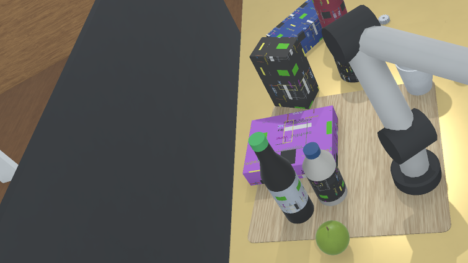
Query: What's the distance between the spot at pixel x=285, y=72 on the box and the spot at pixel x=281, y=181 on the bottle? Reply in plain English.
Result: The distance is about 31.4 centimetres.
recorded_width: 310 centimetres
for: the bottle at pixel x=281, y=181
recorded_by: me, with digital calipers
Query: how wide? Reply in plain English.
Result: It looks closer to 5.6 centimetres, so I'd double-check that 310 centimetres.
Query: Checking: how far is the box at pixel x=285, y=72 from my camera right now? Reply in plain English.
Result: Maybe 106.2 centimetres.
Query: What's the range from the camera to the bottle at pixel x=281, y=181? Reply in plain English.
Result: 83.4 centimetres.
